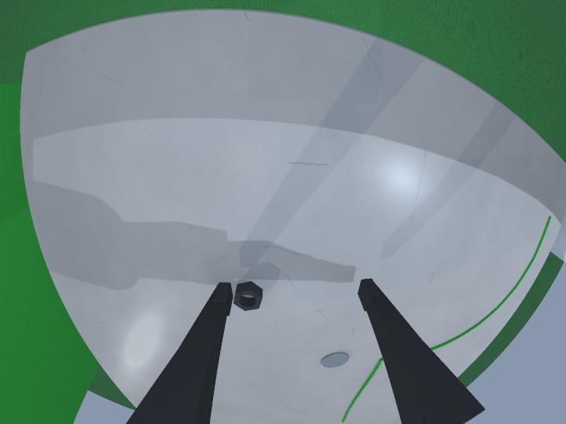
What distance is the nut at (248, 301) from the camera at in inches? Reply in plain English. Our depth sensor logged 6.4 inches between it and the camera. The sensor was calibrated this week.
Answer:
That's 6.4 inches.
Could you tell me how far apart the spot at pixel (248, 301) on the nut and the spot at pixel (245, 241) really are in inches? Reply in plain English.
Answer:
Straight line: 1.9 inches.
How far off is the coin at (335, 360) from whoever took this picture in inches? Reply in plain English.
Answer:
It's 8 inches away.
